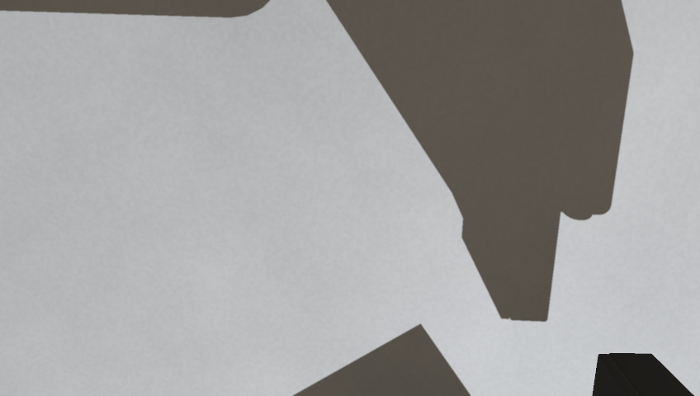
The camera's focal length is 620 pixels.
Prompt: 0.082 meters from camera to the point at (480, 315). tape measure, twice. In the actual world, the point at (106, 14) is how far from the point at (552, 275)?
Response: 0.064 meters.

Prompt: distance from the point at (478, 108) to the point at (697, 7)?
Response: 0.027 meters.

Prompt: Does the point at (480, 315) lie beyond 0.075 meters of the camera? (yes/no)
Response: Yes.

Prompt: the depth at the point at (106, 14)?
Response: 0.072 meters.

